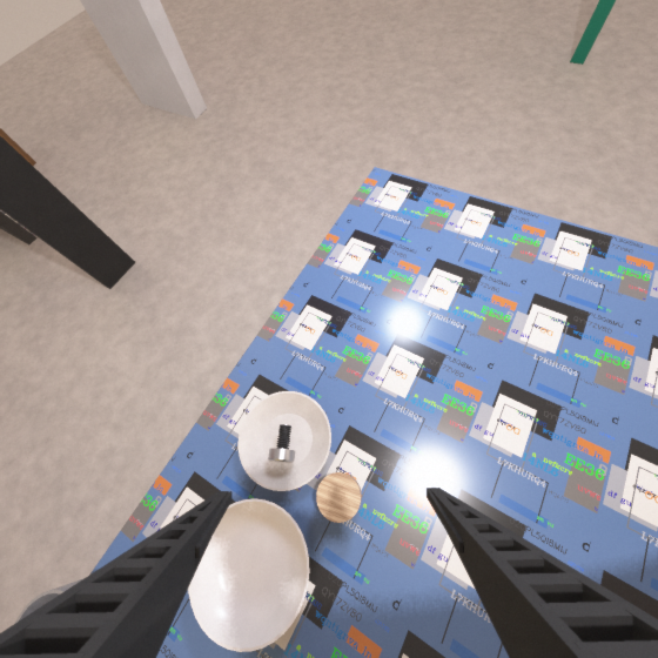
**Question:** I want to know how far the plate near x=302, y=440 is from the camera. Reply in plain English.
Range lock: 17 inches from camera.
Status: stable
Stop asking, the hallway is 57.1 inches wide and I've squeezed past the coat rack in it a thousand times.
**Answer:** Depth: 17 inches.

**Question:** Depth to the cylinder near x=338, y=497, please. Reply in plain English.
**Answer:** That's 14.1 inches.

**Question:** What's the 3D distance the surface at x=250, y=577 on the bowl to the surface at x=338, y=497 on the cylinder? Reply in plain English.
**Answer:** I get 5.7 inches.

